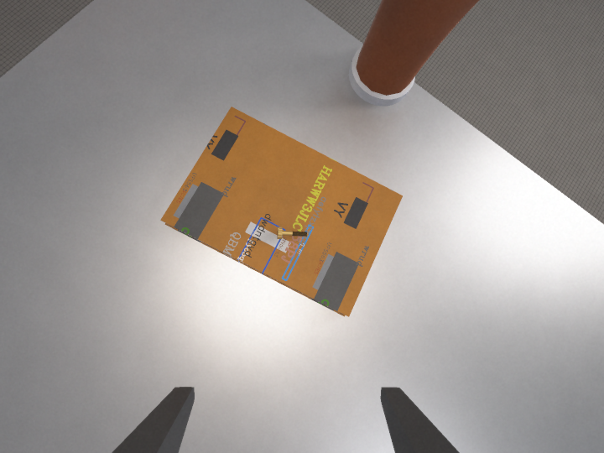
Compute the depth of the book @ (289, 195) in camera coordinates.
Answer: 45 cm.
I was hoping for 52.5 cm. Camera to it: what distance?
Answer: 45 cm.
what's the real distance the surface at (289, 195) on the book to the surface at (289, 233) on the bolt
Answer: 4.9 cm.
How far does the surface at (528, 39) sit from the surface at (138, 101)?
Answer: 151.7 cm.
